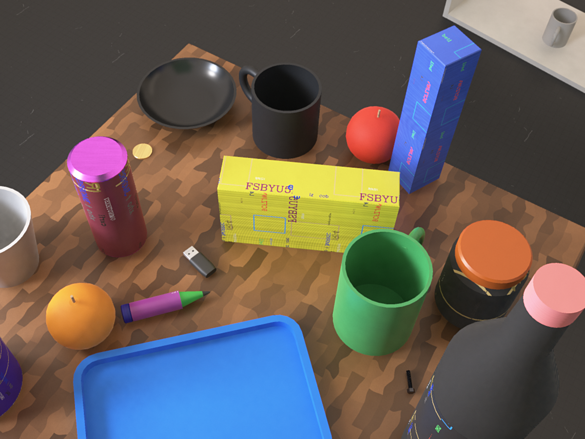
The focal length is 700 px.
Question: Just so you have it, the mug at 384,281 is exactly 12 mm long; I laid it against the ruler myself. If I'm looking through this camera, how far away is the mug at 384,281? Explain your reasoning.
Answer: 12 mm can't be right, so I'll go by the picture.
Real size ≈ 12.3 cm
Opposite edges: (372, 355), (393, 230)
Size in pixels = √((393 - 372)² + (355 - 230)²) = 127 px
Depth = focal length · real size / size in pixels = 700 · 12.3 / 127 = 67.8 cm
